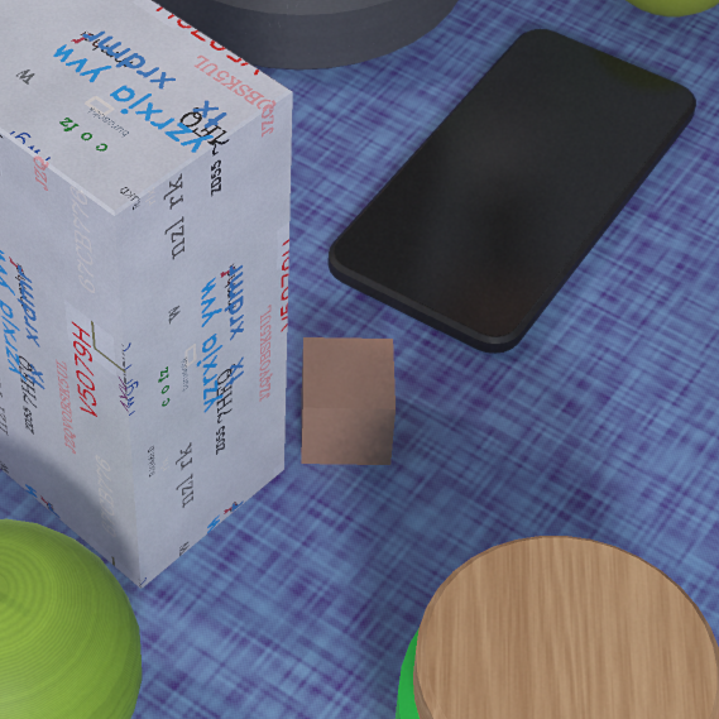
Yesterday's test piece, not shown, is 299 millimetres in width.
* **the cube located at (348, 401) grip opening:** 29 millimetres.
